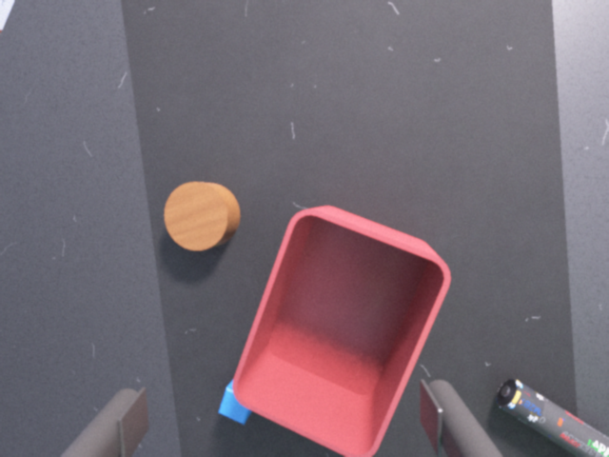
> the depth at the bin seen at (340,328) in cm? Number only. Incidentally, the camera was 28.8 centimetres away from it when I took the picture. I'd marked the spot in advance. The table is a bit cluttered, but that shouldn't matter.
28.8
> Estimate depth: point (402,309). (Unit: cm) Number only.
27.7
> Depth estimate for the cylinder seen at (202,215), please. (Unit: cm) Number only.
27.9
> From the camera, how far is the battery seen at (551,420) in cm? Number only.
24.6
